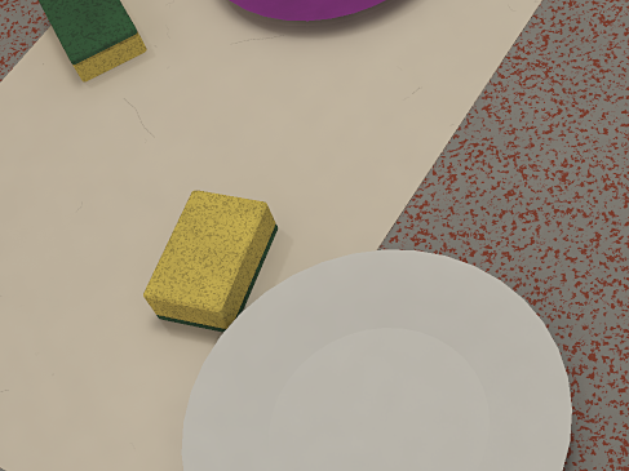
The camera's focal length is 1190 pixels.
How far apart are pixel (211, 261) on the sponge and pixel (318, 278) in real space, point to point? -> about 8 cm
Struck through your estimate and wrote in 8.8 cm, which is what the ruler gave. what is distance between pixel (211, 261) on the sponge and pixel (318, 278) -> 8.8 cm
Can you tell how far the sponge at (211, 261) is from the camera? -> about 97.5 cm
